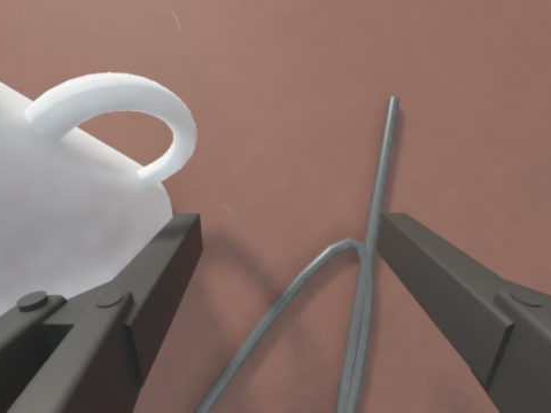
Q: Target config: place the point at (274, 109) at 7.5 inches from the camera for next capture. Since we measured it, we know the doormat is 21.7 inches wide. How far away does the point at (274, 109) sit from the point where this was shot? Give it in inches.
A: 6.5 inches
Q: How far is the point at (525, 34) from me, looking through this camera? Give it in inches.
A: 7 inches
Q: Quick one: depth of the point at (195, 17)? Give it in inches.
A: 6.8 inches
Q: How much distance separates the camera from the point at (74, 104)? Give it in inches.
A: 2.6 inches
